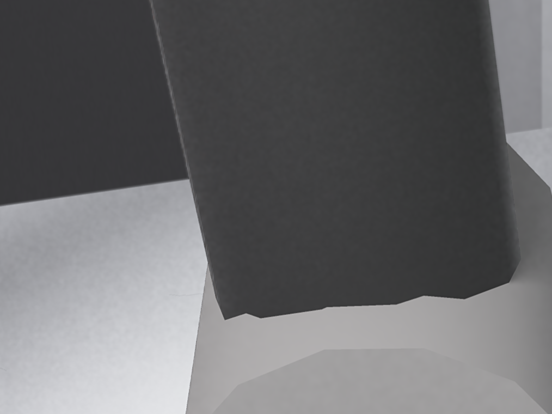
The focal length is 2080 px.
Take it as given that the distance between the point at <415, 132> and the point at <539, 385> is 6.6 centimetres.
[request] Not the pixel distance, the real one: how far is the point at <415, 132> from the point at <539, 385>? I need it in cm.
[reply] The stated value is 6.6 cm.
